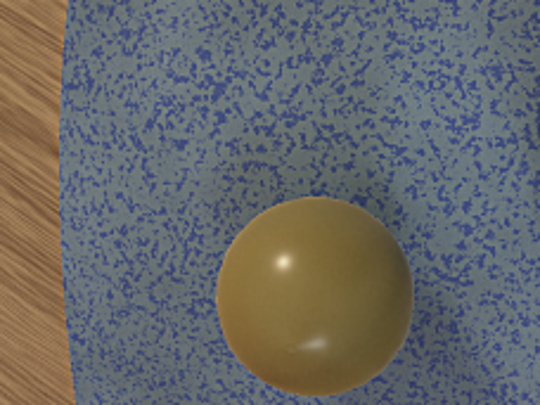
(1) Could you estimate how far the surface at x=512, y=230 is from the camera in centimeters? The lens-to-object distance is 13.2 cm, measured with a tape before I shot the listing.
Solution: 13.2
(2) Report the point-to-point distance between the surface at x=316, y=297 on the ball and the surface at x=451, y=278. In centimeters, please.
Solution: 4.7
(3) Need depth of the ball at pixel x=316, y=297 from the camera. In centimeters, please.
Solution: 10.8
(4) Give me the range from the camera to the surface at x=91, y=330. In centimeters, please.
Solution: 17.5
